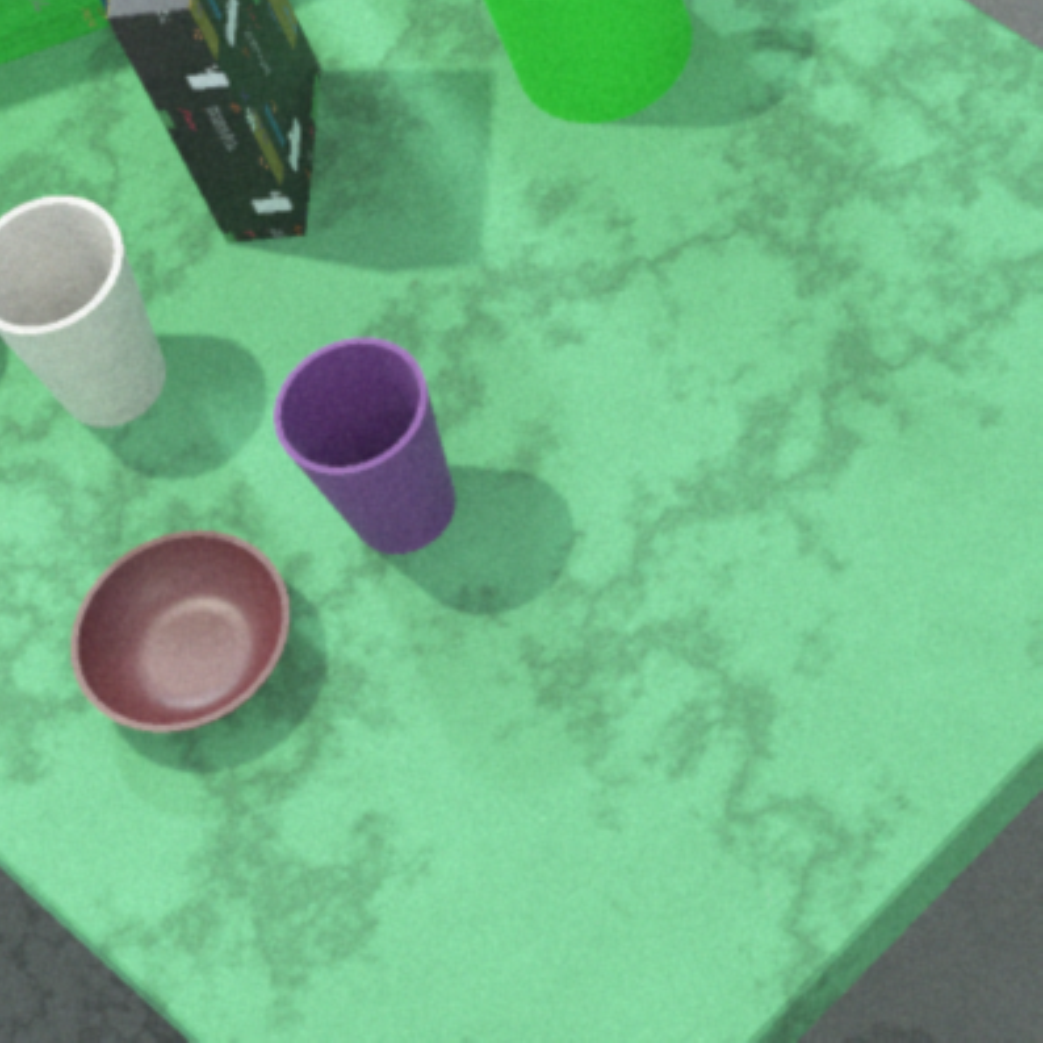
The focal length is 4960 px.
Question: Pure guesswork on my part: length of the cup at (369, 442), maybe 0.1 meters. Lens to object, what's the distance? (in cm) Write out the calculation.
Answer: Real size ≈ 9.4 cm
Edge pixels: (333, 342), (389, 553)
Size in pixels = √((389 - 333)² + (553 - 342)²) = 218 px
Distance = focal length · real size / size in pixels = 4960 · 9.4 / 218 = 213.9 cm
